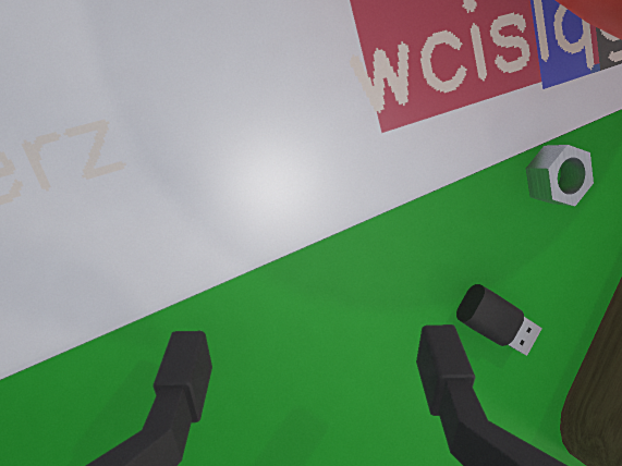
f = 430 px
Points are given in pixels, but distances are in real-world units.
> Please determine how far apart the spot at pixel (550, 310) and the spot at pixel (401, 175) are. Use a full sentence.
As the crow flies, the spot at pixel (550, 310) to the spot at pixel (401, 175) is 8.7 cm.
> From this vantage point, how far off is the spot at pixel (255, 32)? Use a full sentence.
Relative to the camera, the spot at pixel (255, 32) sits at a depth of 11.9 cm.
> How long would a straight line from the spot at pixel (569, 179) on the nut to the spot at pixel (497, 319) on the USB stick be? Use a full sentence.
The Euclidean distance from the spot at pixel (569, 179) on the nut to the spot at pixel (497, 319) on the USB stick measures 5.9 cm.
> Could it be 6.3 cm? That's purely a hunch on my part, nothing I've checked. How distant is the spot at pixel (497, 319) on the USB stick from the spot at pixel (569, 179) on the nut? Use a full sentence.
The vector from the spot at pixel (569, 179) on the nut to the spot at pixel (497, 319) on the USB stick has a length of 5.9 cm.
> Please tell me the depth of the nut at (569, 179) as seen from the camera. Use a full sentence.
The distance between the lens and the nut at (569, 179) is 15.6 cm.
